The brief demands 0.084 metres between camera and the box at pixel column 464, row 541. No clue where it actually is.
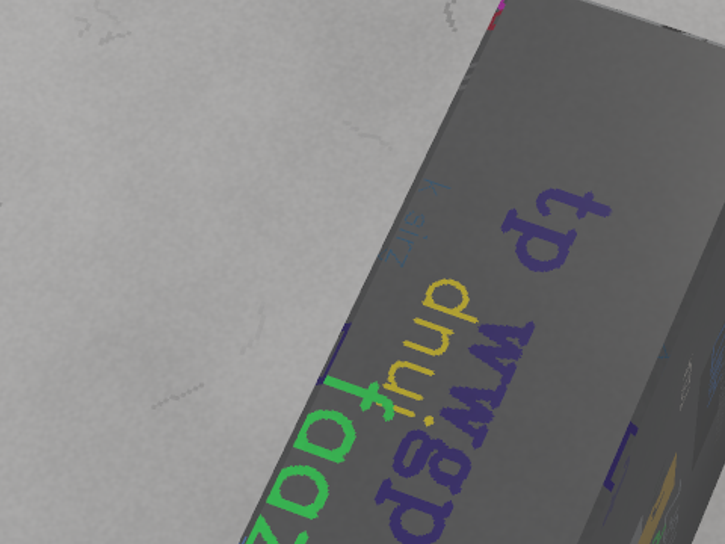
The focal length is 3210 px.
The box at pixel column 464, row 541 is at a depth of 0.271 metres.
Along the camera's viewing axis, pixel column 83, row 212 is 0.369 metres out.
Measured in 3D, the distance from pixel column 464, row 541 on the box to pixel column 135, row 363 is 0.095 metres.
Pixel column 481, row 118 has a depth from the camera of 0.291 metres.
